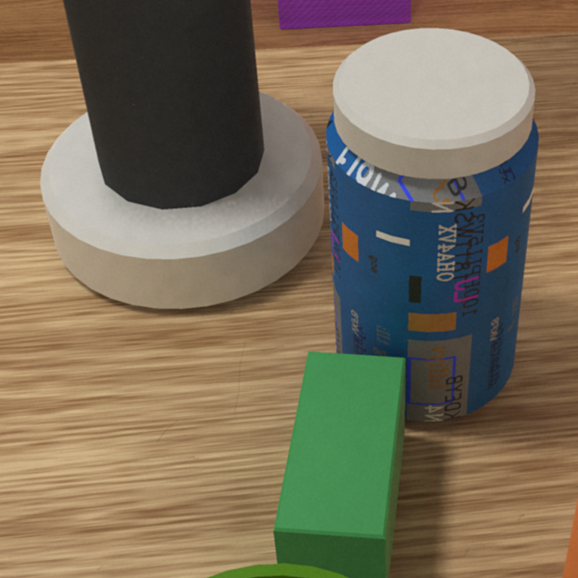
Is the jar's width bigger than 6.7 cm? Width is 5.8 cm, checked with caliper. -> no
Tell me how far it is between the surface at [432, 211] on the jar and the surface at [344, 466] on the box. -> 7.5 cm
